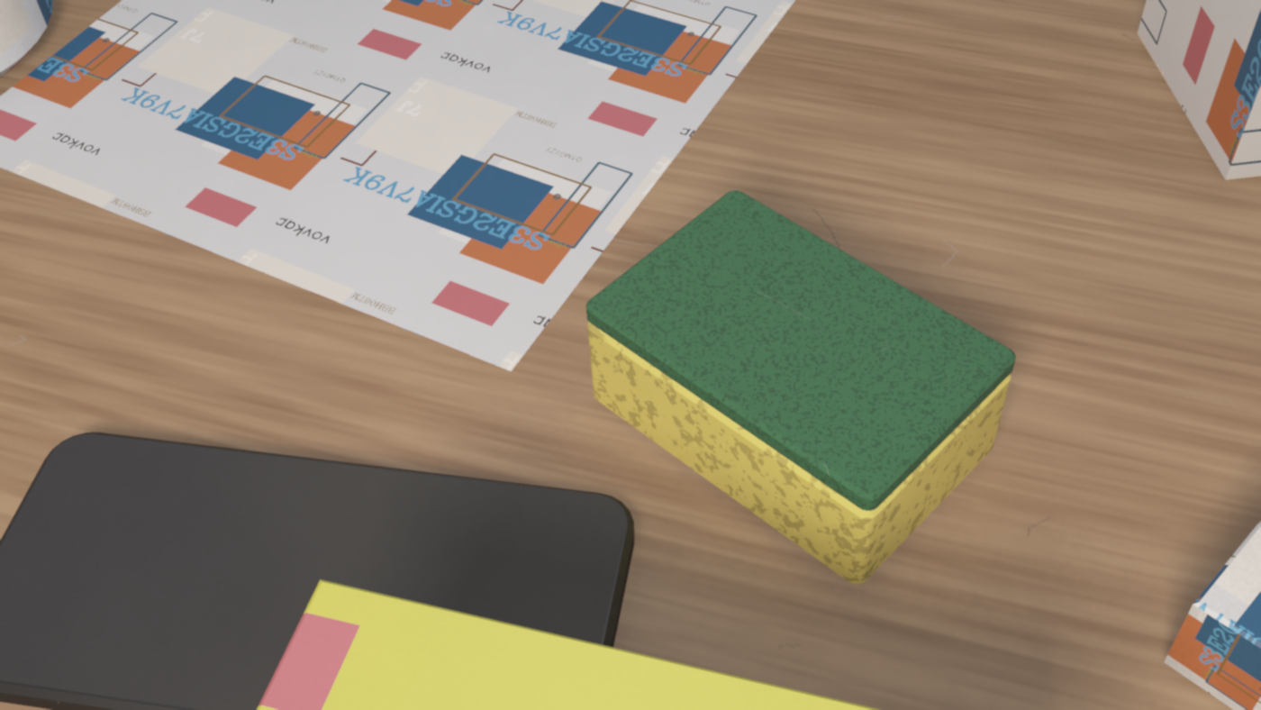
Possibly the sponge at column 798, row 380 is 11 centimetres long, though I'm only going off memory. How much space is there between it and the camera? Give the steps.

Physical span ~ 9.3 cm
Opposite edges: (643, 258), (957, 485)
Span in pixels = sqrt((957 - 643)**2 + (485 - 258)**2) = 387 px
Focal length ~ 1430 px
Distance from the camera = focal length * physical span / span in pixels = 1430 * 9.3 / 387 = 34.4 cm
